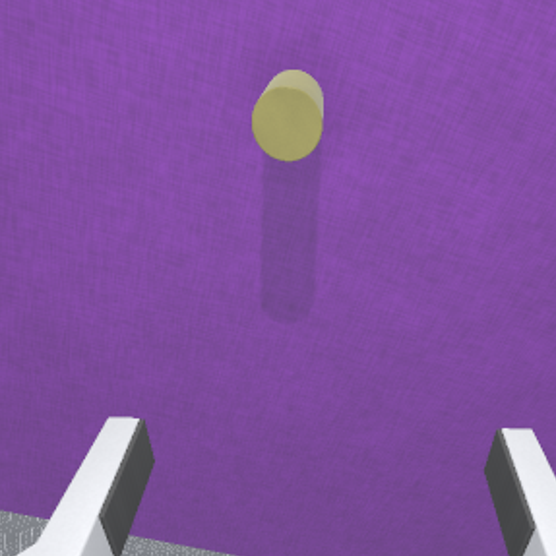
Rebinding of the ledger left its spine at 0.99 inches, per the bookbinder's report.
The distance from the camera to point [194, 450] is 21.1 inches.
